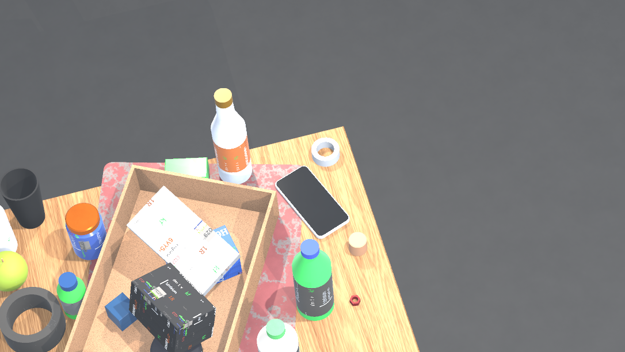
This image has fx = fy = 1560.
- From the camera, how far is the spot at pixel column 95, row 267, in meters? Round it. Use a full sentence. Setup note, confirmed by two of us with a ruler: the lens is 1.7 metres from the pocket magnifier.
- Relative to the camera, the spot at pixel column 95, row 267 sits at a depth of 2.6 metres.
